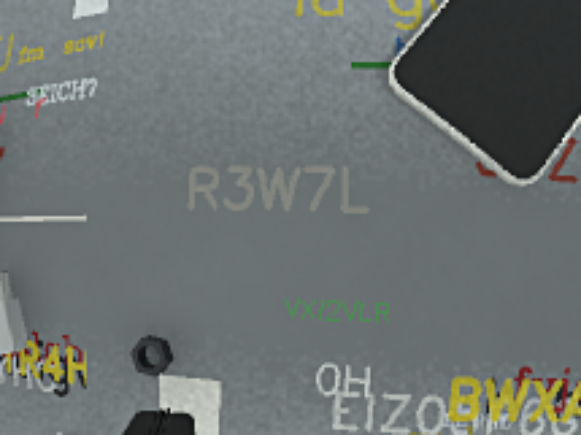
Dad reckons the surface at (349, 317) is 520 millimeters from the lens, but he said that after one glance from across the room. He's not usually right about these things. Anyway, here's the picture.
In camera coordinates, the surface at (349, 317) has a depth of 207 millimeters.
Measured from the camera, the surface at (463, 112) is 197 millimeters away.
